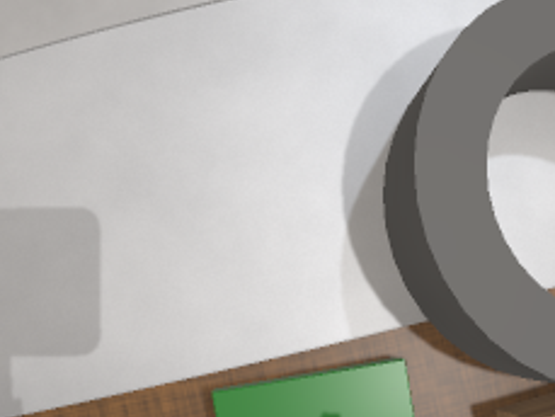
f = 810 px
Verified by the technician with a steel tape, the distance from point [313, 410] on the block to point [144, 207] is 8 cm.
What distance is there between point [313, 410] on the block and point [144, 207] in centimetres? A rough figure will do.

8 cm

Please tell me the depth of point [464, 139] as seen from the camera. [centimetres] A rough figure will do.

20 cm

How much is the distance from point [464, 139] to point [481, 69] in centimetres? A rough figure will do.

2 cm

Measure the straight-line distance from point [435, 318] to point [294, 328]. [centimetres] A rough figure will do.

4 cm

